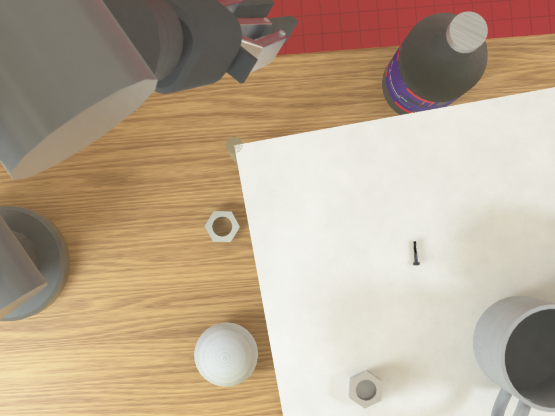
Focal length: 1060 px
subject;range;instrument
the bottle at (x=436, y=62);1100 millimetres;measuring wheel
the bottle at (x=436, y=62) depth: 1100 millimetres
